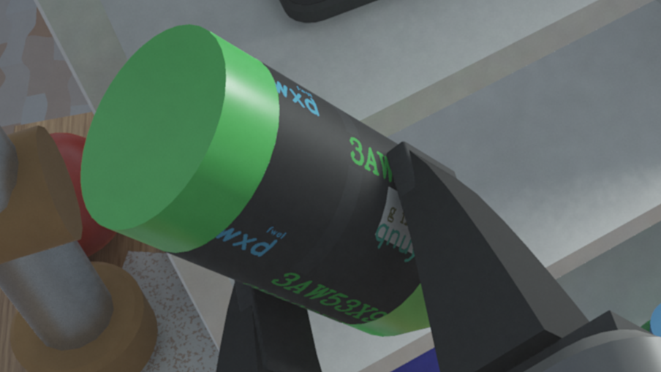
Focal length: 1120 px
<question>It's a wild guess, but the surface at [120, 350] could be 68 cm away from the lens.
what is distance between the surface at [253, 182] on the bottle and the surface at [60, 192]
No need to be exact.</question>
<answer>Approx. 36 cm</answer>
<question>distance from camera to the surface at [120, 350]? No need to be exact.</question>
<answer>Approx. 64 cm</answer>
